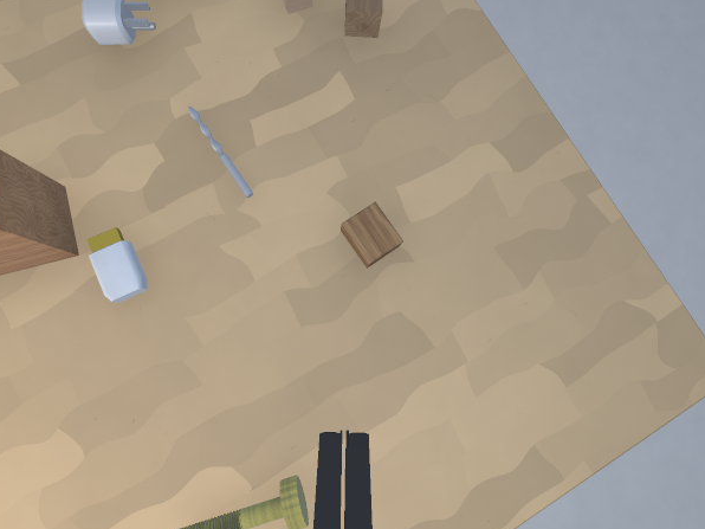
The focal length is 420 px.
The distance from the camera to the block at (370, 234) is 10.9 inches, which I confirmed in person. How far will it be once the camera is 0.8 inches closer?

It works out to 10.1 inches.

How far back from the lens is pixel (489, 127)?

12.4 inches.

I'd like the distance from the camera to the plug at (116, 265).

Depth: 10.6 inches.

